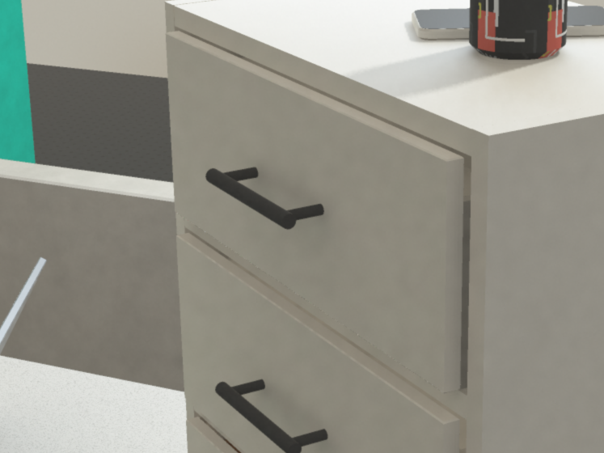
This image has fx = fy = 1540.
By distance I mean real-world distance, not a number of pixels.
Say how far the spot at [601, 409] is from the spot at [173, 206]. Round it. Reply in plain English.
That's roughly 156 centimeters.
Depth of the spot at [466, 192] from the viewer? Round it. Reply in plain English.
I'd estimate 130 centimeters.
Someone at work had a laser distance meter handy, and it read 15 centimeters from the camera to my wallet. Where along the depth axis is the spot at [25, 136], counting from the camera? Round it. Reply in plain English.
409 centimeters, roughly.
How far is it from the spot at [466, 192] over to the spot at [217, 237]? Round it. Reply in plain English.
About 23 centimeters apart.
